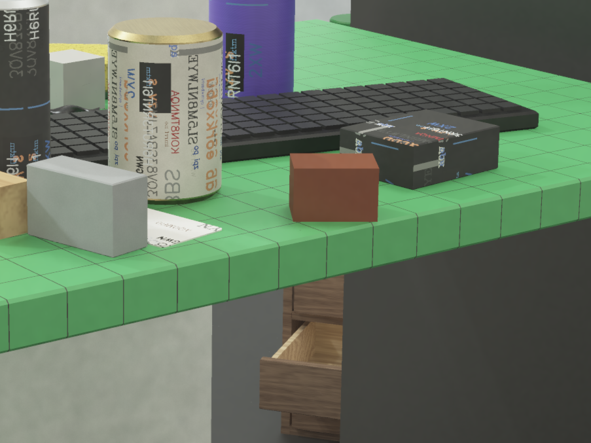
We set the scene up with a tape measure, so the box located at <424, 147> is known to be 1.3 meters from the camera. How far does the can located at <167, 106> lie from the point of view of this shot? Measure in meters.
The camera is 1.2 meters from the can located at <167, 106>.
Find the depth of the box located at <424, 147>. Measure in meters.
That's 1.3 meters.
